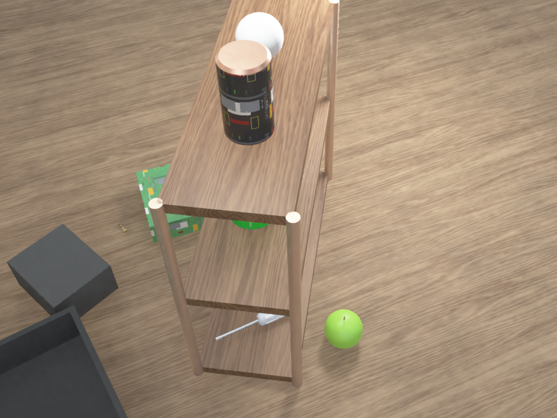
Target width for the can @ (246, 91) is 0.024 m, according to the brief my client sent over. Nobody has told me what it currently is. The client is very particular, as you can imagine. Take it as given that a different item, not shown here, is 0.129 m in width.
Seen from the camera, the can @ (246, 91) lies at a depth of 0.793 m.
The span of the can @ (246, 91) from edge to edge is 0.064 m.
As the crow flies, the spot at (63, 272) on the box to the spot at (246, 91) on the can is 0.566 m.
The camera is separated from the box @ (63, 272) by 1.147 m.
